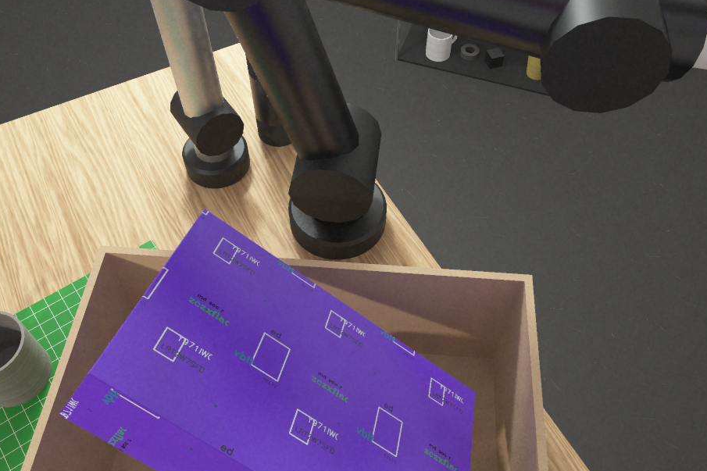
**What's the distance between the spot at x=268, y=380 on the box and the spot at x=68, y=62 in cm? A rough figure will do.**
208 cm

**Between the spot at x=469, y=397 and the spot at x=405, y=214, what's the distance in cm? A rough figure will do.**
130 cm

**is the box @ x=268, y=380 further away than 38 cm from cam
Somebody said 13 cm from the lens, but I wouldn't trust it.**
yes

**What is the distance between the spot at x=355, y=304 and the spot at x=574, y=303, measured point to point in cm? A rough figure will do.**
120 cm

